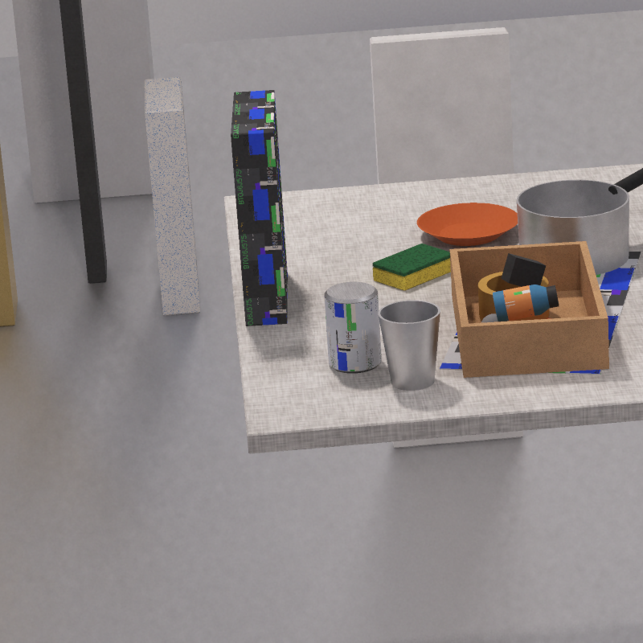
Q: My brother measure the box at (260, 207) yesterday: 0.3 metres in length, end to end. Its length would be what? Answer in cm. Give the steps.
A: Actual size = 30.0 cm (your figure)
No estimate is needed, so the answer is 30.0 cm.
